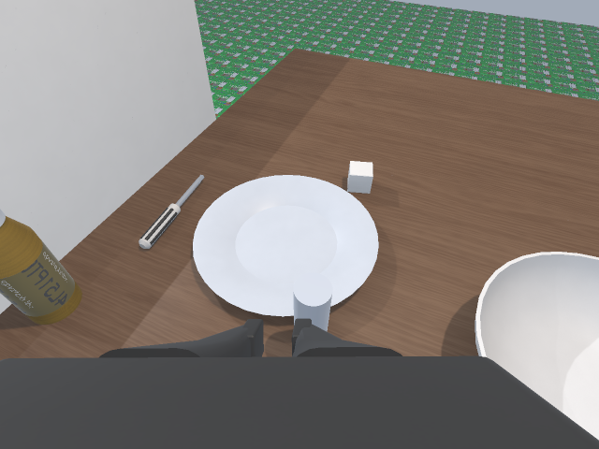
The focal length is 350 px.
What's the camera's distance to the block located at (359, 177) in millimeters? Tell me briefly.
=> 414 millimeters, roughly.
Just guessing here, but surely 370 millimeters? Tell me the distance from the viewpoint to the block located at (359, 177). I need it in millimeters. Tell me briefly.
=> 414 millimeters from the camera.
